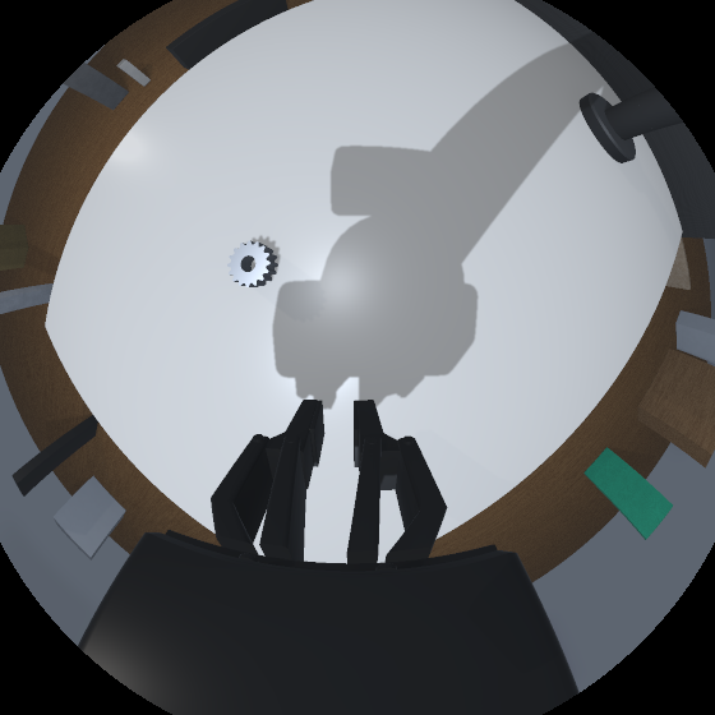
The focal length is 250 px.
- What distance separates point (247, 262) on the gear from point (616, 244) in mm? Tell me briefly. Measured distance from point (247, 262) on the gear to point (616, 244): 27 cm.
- The stated value is 270 millimeters.
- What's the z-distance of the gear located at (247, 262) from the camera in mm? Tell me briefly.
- That's 110 millimeters.
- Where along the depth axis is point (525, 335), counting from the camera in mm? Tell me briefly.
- 130 millimeters from the camera.
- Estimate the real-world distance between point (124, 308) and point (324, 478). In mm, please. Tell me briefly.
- Straight line: 185 millimeters.
